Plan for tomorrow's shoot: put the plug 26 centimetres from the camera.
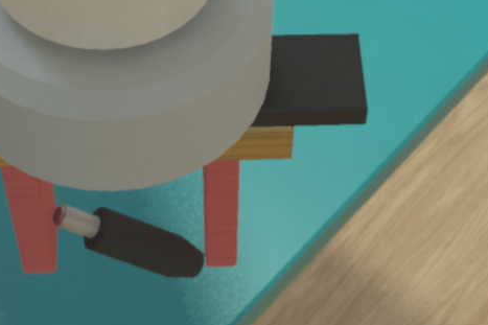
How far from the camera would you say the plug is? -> 33 centimetres.
